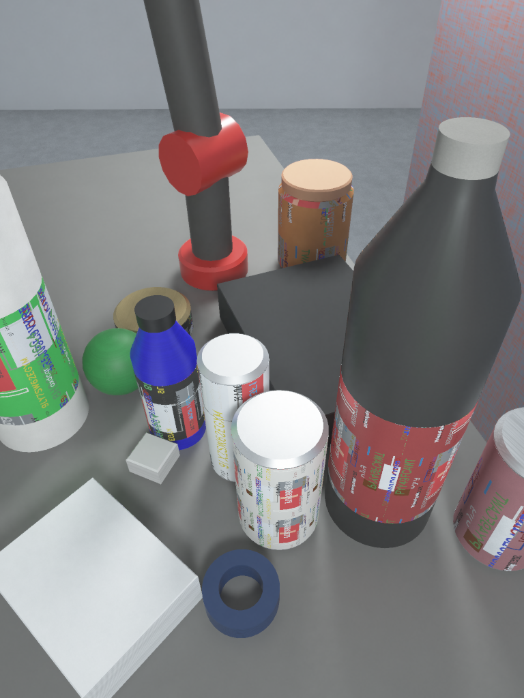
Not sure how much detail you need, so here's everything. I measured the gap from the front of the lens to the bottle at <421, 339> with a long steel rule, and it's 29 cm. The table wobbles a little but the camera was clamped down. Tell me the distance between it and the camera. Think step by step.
Depth ~ 29.0 cm, as given
No estimate is needed, so the answer is 29.0 cm.
